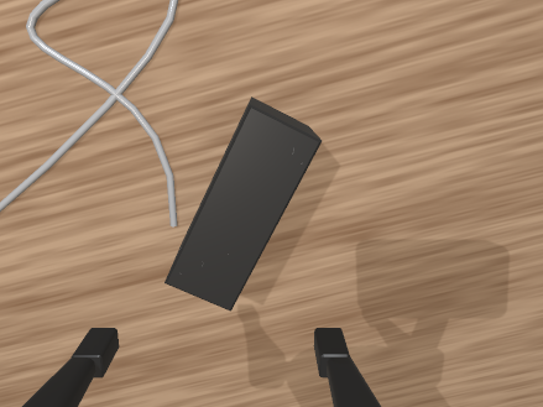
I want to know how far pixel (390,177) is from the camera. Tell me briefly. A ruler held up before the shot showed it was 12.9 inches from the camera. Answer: The distance from the camera to pixel (390,177) is 12.9 inches.
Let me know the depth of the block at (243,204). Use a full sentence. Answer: Relative to the camera, the block at (243,204) sits at a depth of 10 inches.
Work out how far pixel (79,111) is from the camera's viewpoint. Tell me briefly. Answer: In camera coordinates, pixel (79,111) has a depth of 12.1 inches.
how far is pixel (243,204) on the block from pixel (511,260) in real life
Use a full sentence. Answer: Taking depth into account, pixel (243,204) on the block and pixel (511,260) are 9.2 inches apart.
